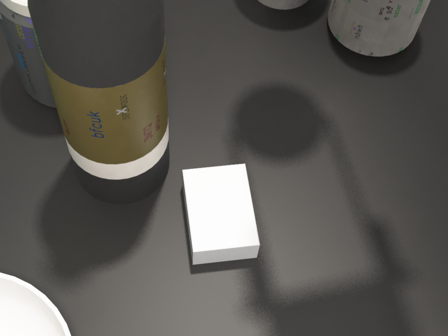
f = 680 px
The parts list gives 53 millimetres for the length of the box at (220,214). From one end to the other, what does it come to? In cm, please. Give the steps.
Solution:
True size = 5.3 cm, as given
There's nothing to calculate: the length is 5.3 cm.
